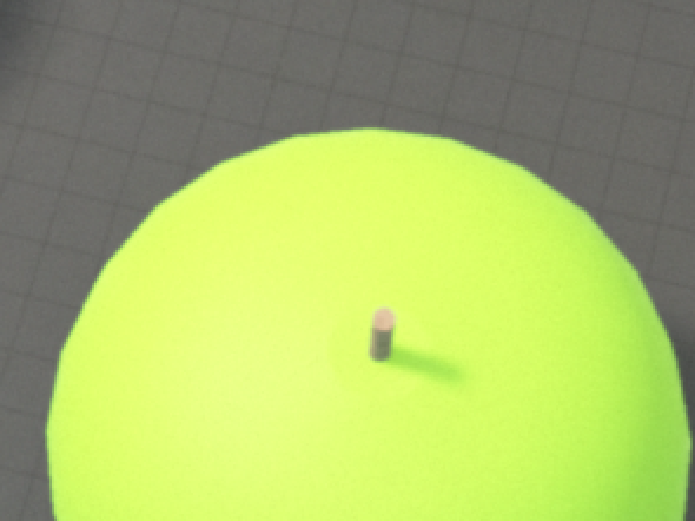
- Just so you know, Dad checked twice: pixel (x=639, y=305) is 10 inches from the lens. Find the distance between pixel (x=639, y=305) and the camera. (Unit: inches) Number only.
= 10
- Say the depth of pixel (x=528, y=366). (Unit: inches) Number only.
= 9
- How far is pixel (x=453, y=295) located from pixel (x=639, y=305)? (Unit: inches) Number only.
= 1
